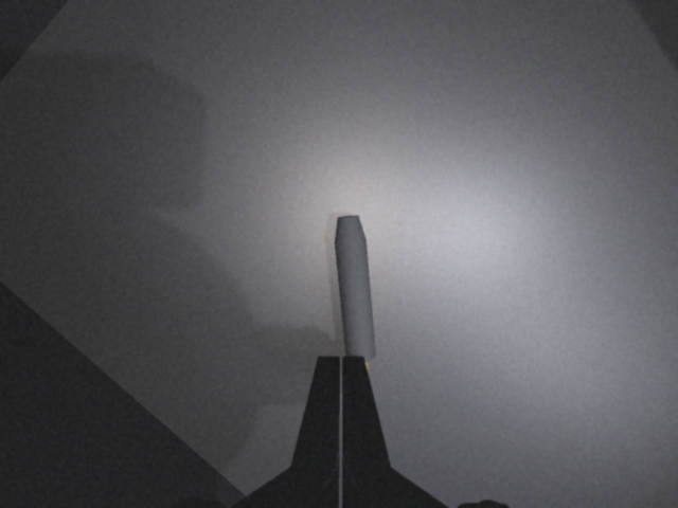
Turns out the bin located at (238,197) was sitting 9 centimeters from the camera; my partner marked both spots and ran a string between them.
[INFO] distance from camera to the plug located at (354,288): 9 centimeters
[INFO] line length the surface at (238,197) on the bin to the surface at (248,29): 4 centimeters
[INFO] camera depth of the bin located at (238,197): 9 centimeters
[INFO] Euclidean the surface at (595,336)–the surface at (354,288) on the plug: 8 centimeters
